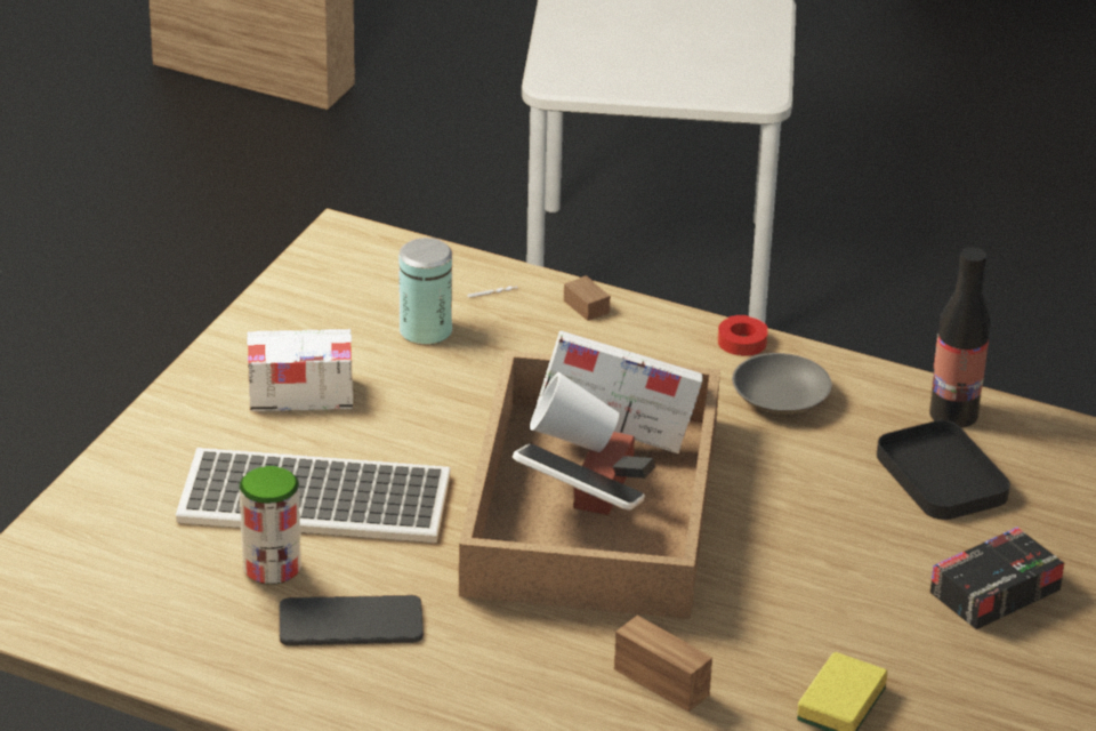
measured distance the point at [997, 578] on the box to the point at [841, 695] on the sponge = 0.26 metres
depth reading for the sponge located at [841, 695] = 3.2 metres
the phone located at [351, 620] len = 0.16 metres
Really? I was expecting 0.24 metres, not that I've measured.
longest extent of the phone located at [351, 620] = 0.16 metres
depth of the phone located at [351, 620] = 3.31 metres
